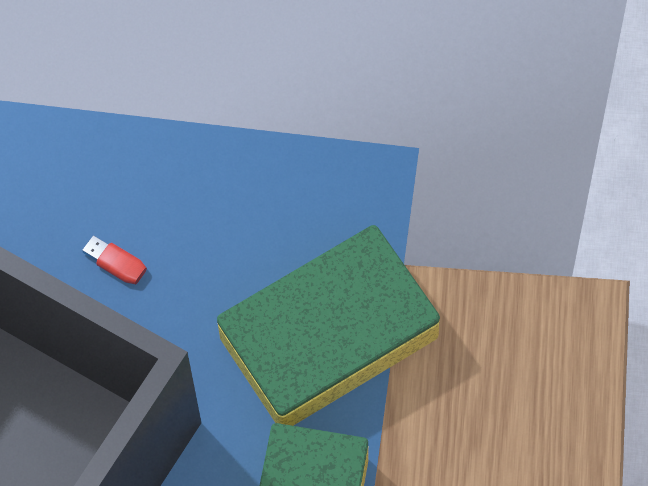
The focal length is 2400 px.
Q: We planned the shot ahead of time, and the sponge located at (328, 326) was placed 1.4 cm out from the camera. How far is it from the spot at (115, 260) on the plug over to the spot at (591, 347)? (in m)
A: ~0.3 metres.
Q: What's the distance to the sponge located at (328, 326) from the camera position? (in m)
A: That 1.4 cm doesn't fit this picture. I'd estimate 1.43 metres.
